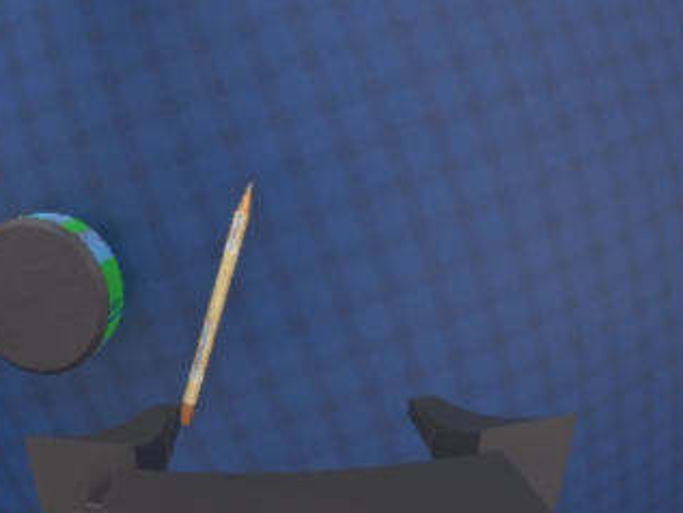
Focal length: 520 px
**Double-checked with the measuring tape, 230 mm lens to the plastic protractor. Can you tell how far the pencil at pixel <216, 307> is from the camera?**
271 mm

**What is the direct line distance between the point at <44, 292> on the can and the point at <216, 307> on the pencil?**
91 mm

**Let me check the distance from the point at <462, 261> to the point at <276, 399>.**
131 mm

